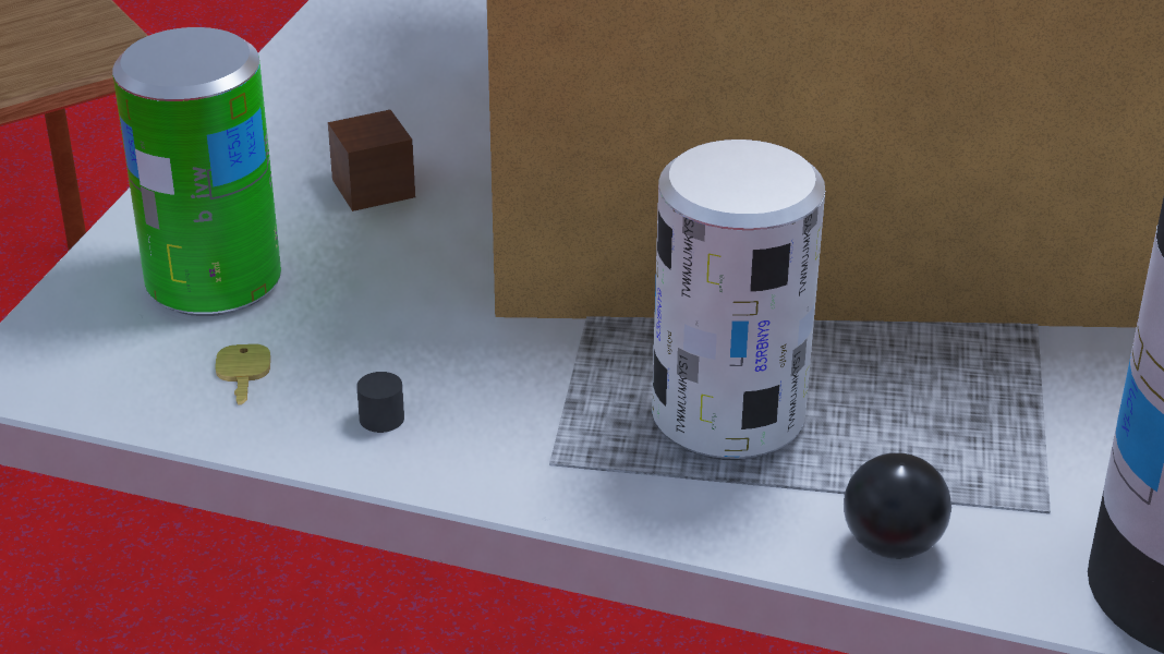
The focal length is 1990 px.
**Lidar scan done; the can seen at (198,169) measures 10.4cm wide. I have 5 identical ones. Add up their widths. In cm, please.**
52

